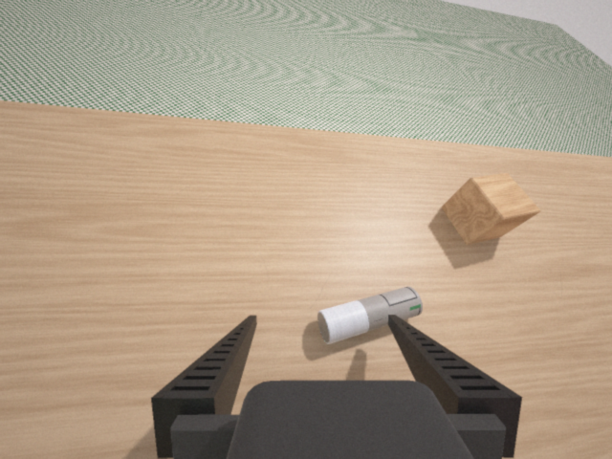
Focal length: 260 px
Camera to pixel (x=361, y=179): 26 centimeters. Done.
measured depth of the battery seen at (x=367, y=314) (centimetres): 17
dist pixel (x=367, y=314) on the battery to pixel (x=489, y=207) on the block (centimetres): 14
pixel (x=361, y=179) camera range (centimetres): 26
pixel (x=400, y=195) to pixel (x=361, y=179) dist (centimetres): 4
